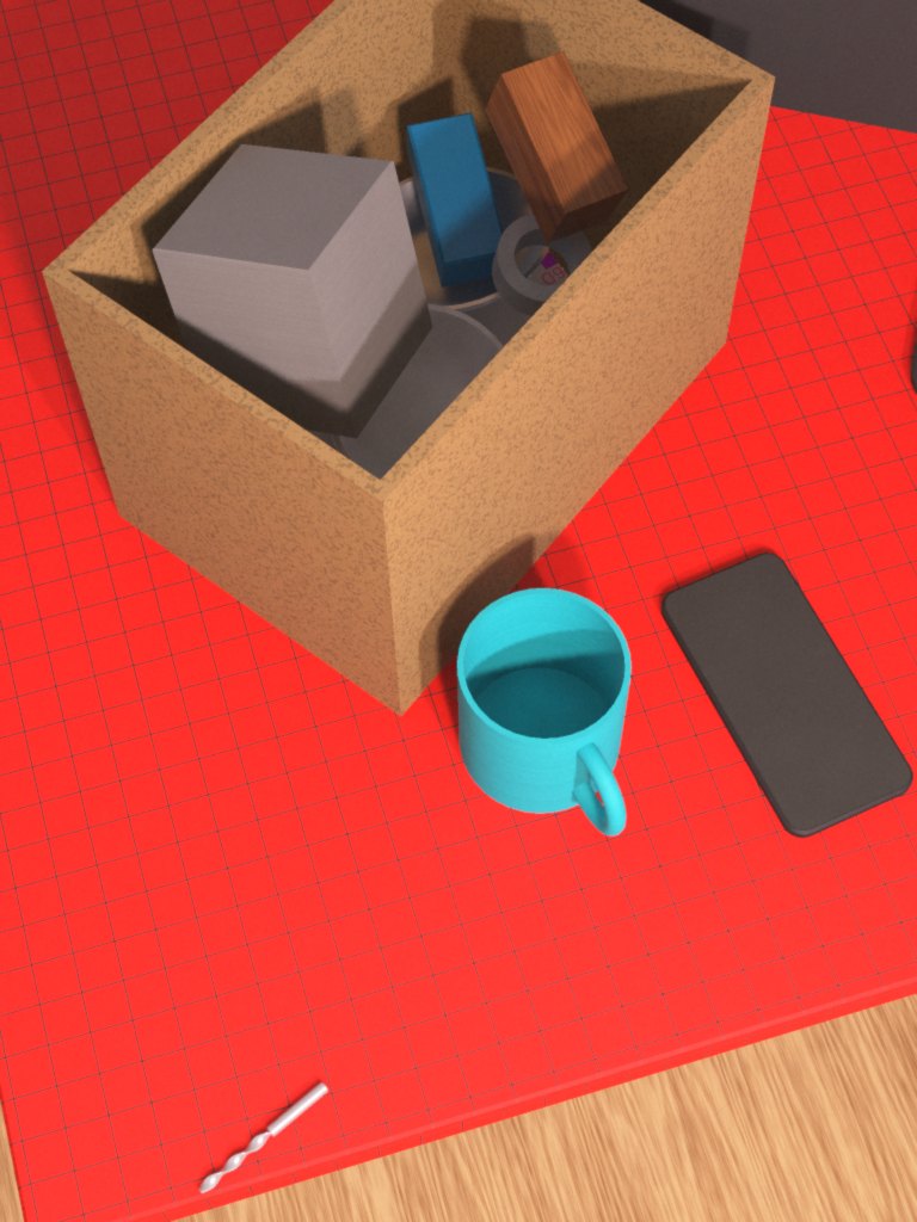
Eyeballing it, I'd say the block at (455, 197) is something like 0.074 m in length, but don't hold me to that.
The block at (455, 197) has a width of 0.038 m.
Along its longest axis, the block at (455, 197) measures 0.087 m.
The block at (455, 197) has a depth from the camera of 1.041 m.
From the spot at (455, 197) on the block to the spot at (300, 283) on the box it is 0.184 m.
